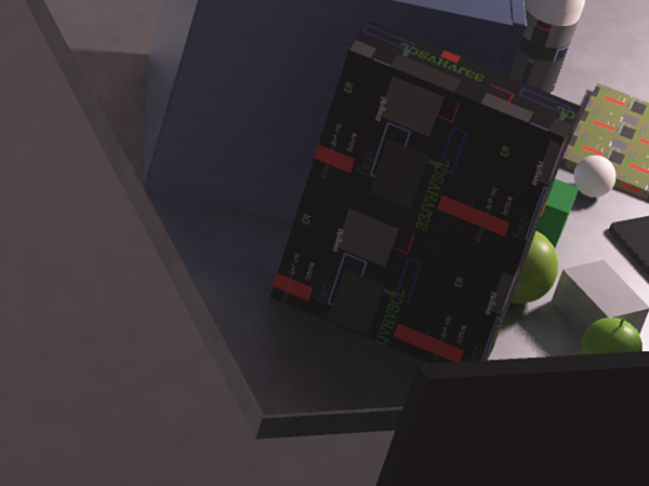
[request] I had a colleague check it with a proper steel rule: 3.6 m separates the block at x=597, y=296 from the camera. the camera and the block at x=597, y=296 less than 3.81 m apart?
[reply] yes
